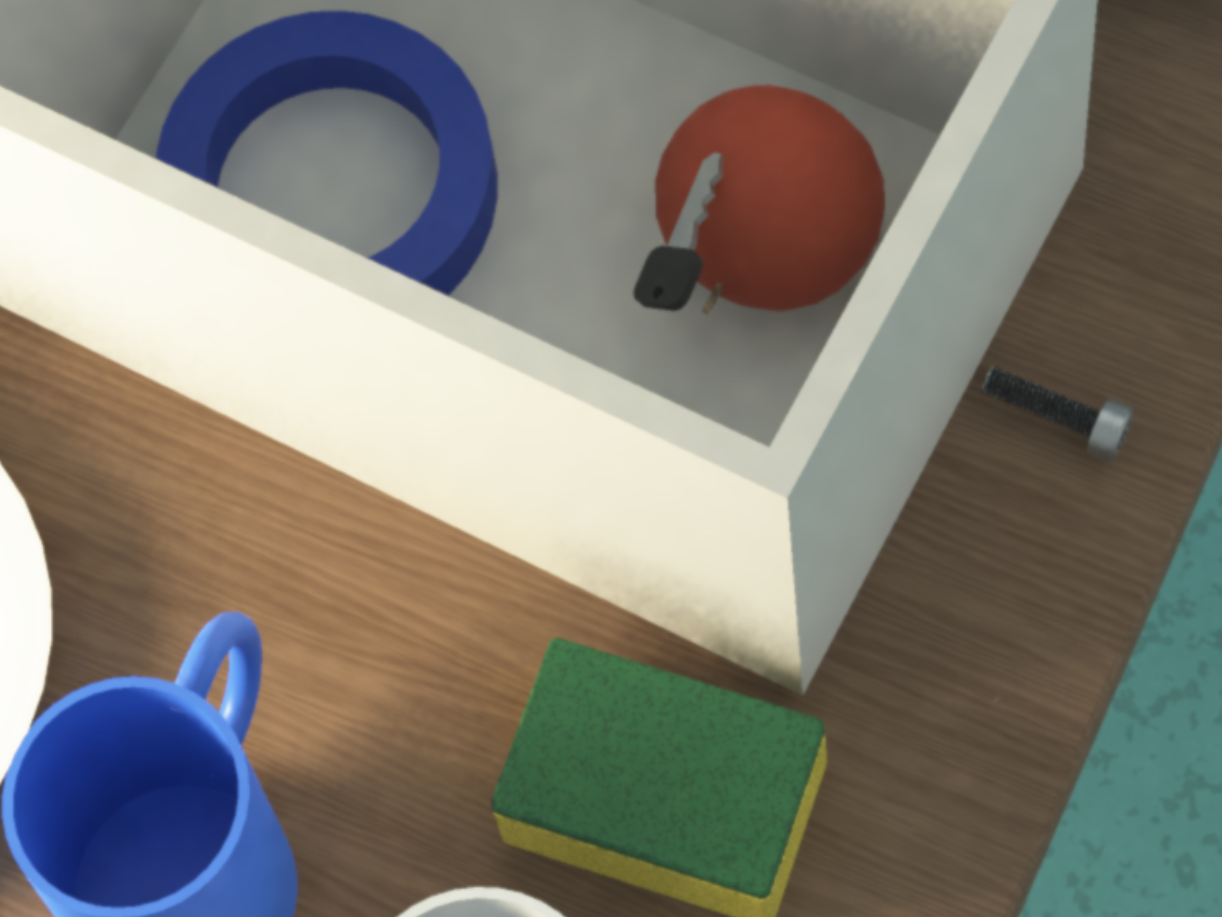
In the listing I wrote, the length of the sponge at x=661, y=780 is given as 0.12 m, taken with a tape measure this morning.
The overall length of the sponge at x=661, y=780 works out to 0.12 m.
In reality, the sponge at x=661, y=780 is 0.08 m wide.
